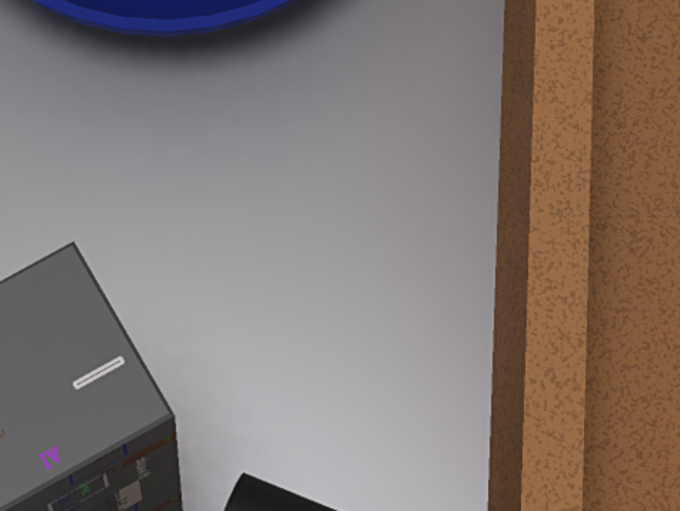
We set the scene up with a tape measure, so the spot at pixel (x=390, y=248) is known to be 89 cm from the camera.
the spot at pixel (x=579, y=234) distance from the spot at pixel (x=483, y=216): 11.3 cm.
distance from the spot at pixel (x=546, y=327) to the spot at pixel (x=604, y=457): 10.7 cm.
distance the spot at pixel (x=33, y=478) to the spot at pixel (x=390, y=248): 28.4 cm.
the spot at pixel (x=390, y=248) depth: 89 cm.
